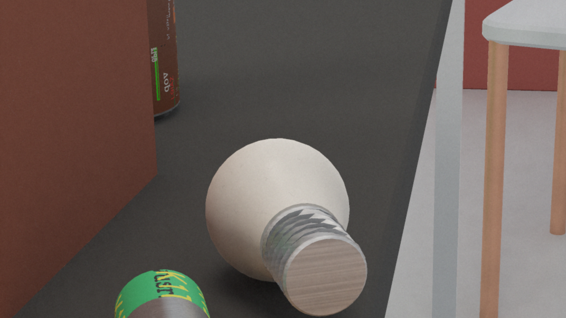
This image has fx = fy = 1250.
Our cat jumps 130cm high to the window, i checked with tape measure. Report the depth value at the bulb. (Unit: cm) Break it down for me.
Physical span ≈ 4.3 cm
Endpoints: (258, 279), (332, 165)
Span in the image = √((332 - 258)² + (279 - 165)²) = 136 px
Distance = focal length · physical span / span in the image = 1250 · 4.3 / 136 = 39.5 cm
